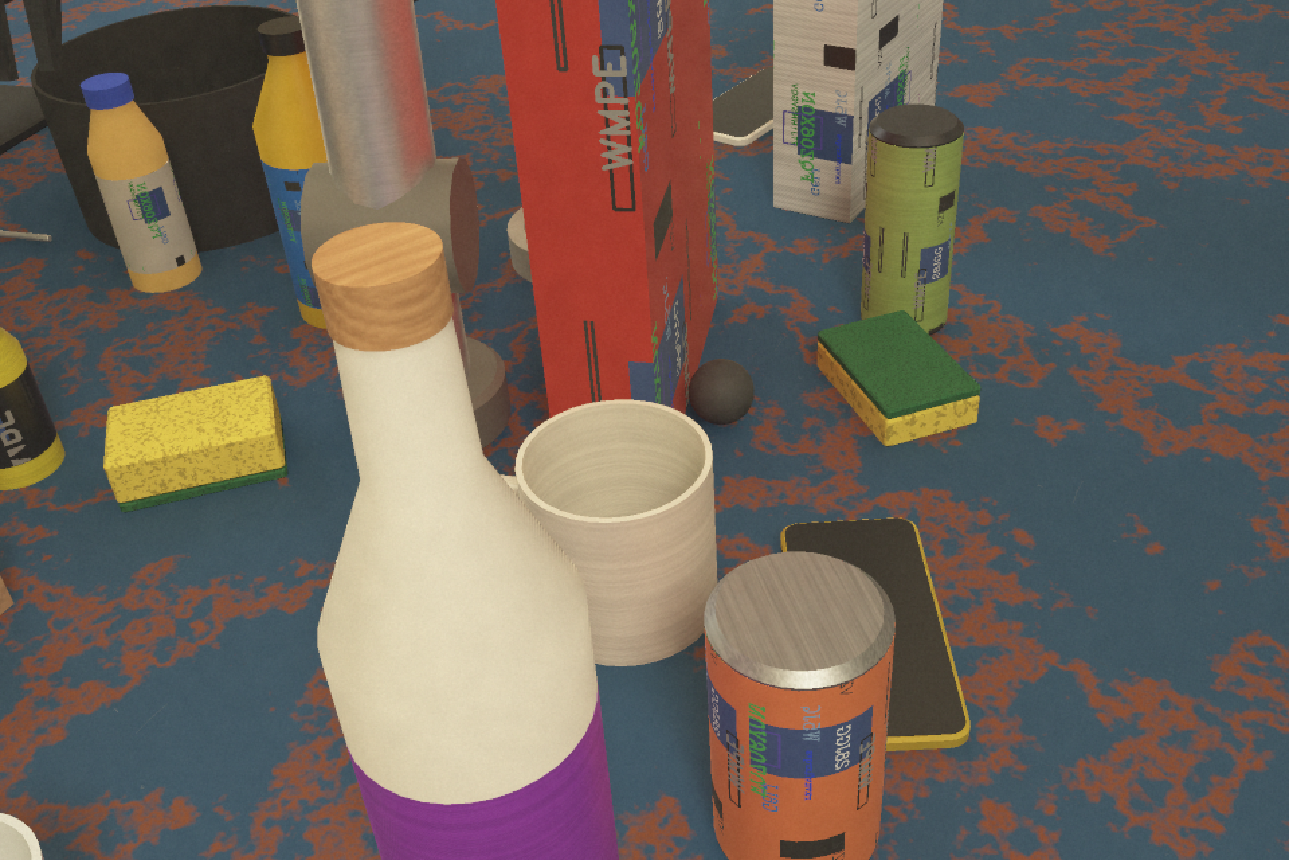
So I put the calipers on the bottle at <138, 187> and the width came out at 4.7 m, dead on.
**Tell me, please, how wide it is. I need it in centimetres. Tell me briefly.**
Roughly 4.7 centimeters. The 4.7 m figure must have the wrong number or unit.

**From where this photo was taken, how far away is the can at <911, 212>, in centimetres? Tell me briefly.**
Estimated at 73.8 centimeters.

